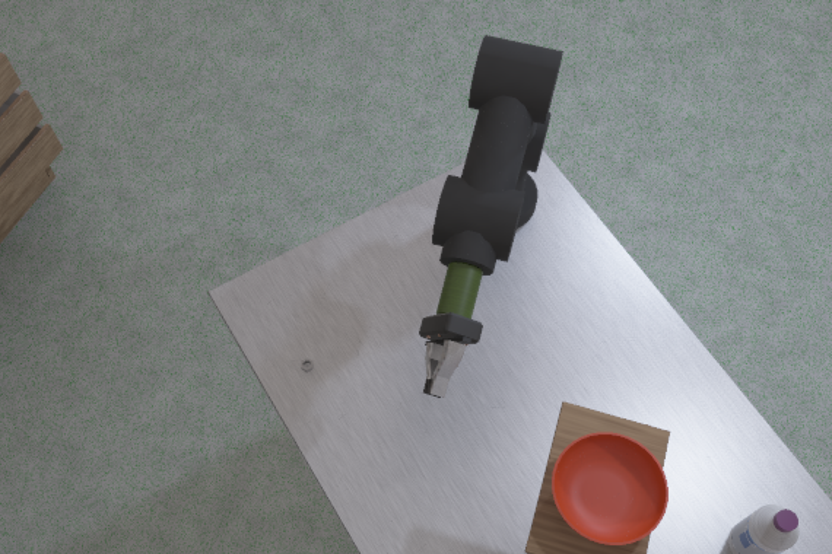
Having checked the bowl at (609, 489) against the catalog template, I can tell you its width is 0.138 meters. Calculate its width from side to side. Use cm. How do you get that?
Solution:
Physical size = 13.8 cm (given)
Answer: 13.8 cm
